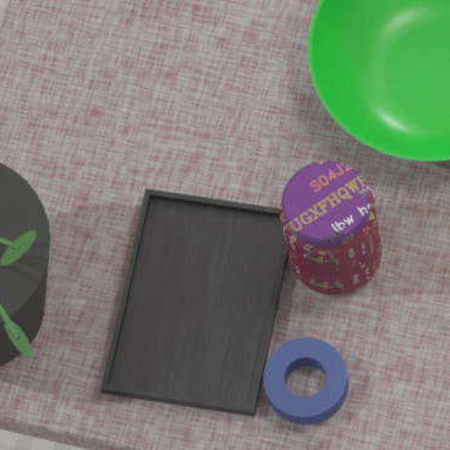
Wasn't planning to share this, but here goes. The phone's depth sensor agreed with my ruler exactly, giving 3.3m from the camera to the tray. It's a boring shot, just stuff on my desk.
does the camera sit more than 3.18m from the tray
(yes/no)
Yes.
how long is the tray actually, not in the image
About 0.19m.
